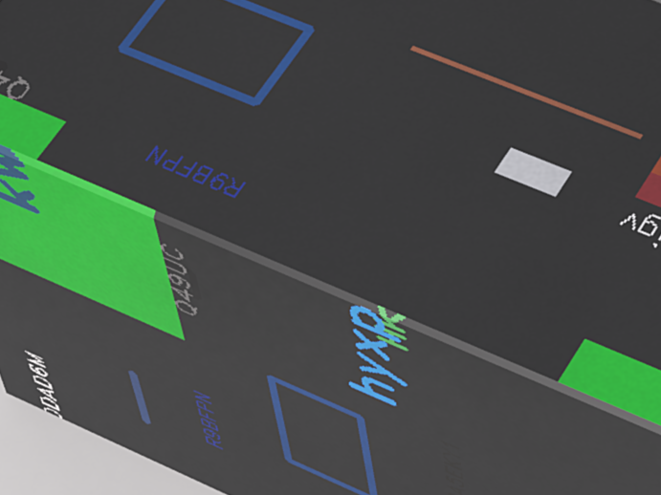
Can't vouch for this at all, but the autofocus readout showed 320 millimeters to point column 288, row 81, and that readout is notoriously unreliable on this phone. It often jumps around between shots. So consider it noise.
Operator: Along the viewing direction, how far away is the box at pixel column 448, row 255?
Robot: Roughly 385 millimeters from the viewpoint.
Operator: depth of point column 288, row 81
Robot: It's 406 millimeters away.
